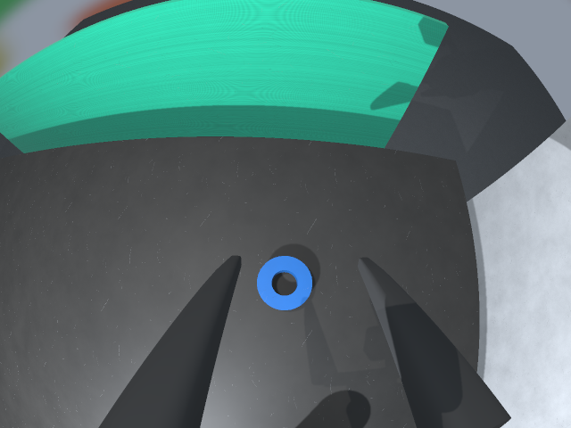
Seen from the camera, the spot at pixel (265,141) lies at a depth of 393 mm.
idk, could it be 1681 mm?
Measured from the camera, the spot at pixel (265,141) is 393 mm away.
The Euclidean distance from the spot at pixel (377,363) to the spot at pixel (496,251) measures 436 mm.
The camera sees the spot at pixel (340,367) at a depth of 270 mm.
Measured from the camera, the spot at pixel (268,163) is 377 mm away.
